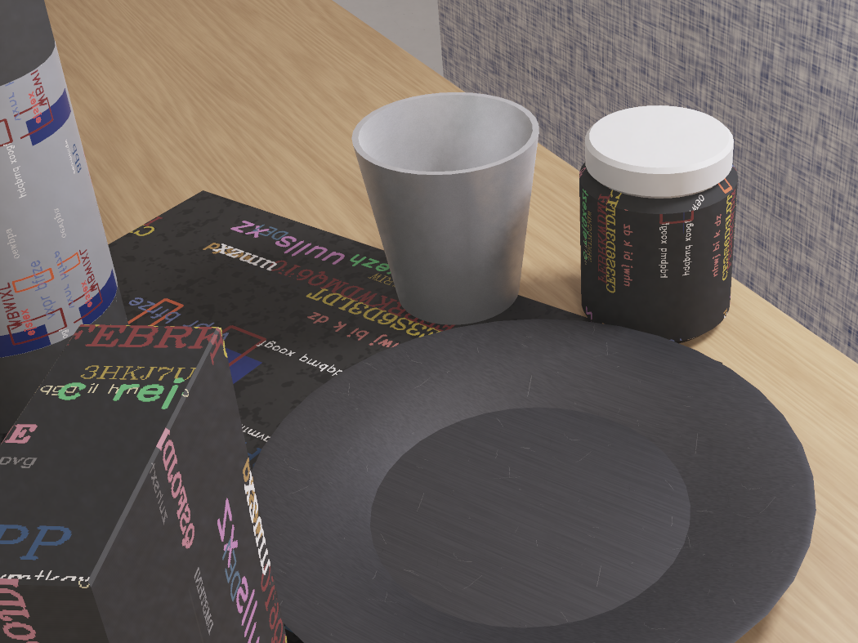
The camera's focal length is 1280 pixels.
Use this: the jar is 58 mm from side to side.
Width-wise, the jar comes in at 58 mm.
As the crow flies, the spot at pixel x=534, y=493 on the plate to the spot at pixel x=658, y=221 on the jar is 110 mm.
